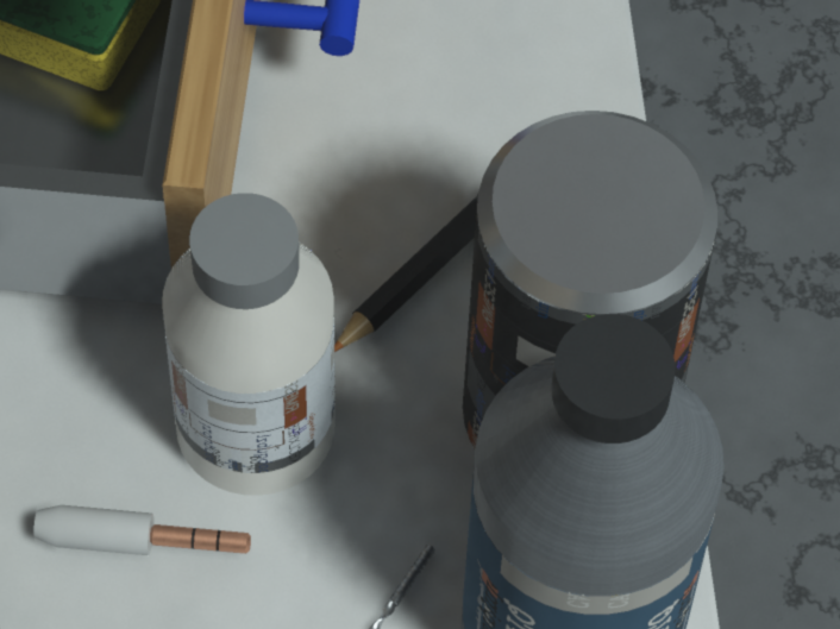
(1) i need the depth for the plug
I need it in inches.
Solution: 33.3 inches
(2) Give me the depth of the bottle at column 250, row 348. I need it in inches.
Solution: 31.4 inches
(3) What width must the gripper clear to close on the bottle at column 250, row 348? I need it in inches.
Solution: 1.9 inches
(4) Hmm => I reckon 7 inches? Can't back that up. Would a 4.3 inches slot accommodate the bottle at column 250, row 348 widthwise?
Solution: yes
